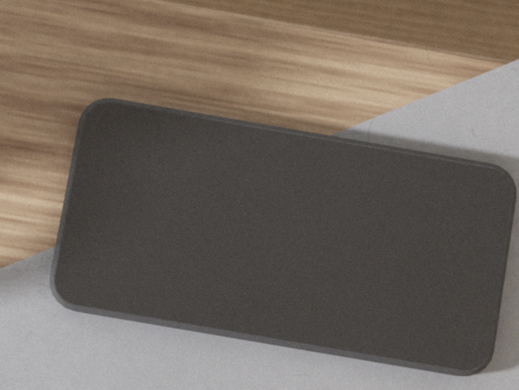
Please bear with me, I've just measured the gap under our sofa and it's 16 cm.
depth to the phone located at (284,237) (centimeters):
48.2
